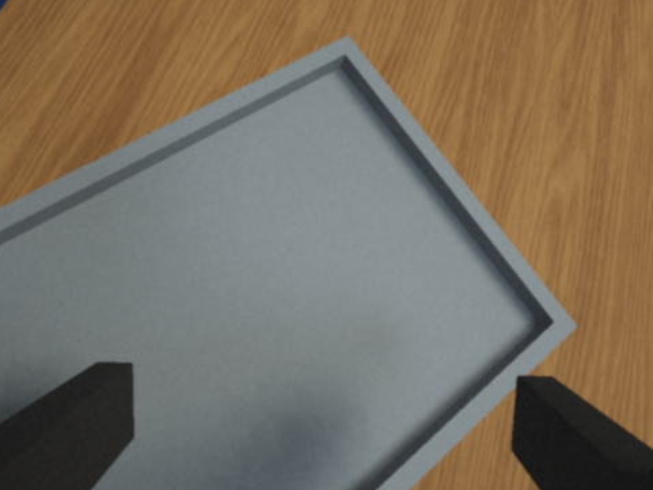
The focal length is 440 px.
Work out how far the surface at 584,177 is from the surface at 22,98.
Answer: Approximately 25.7 cm
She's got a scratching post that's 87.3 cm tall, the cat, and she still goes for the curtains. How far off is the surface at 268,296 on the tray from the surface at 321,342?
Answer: Approximately 2.7 cm
